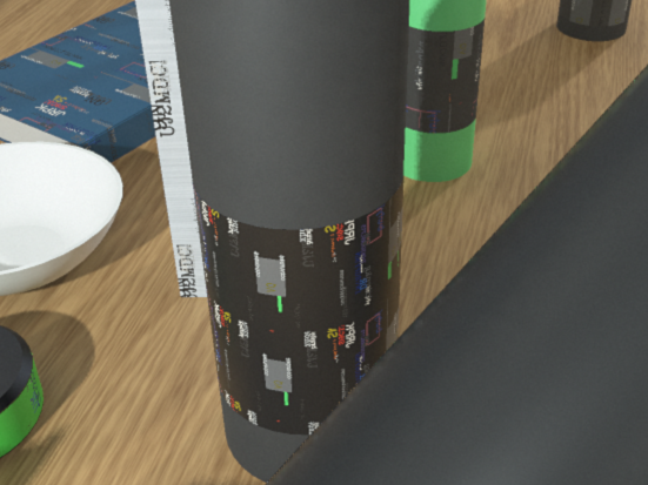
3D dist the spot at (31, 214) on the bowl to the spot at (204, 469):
258 millimeters
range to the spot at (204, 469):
448 millimeters
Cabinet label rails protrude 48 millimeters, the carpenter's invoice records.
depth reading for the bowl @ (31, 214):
621 millimeters
